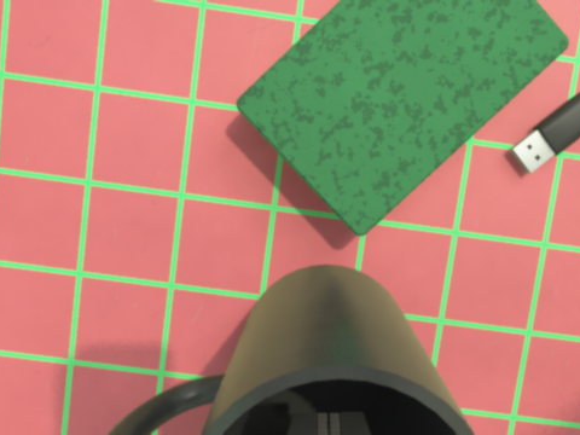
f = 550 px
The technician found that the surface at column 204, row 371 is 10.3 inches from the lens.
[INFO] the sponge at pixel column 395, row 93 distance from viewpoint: 8.5 inches
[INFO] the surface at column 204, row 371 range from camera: 10.3 inches
